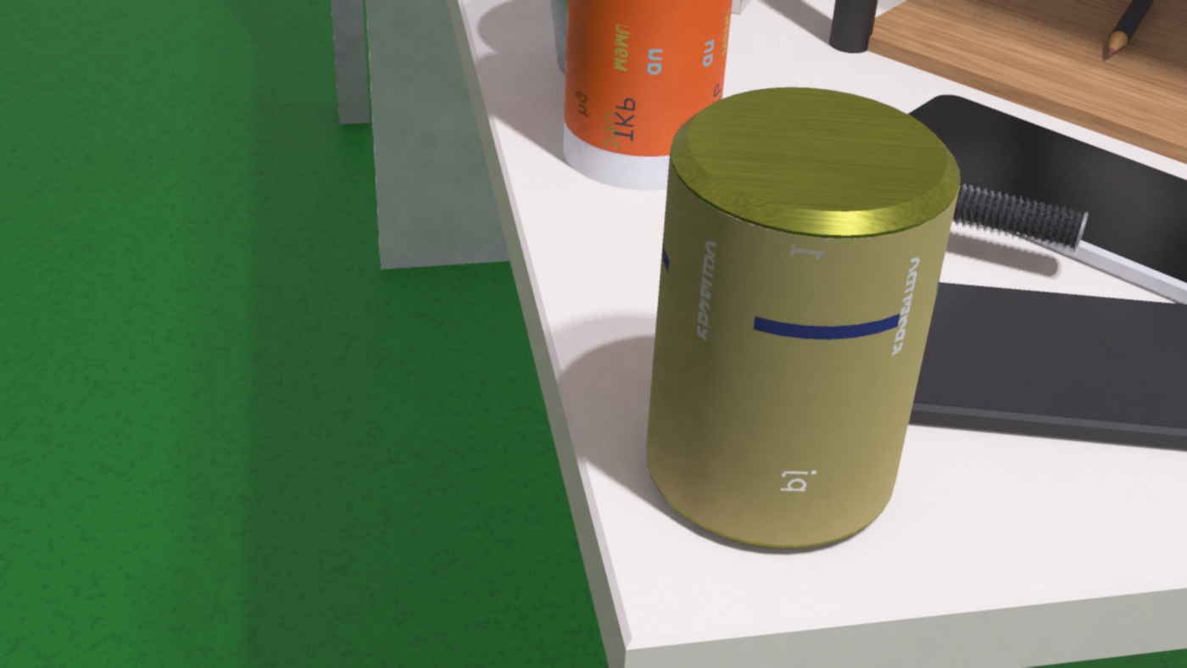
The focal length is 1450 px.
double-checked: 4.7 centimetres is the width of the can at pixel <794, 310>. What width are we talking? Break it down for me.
Physical span = 4.7 cm, as given
No estimate is needed, so the answer is 4.7 cm.
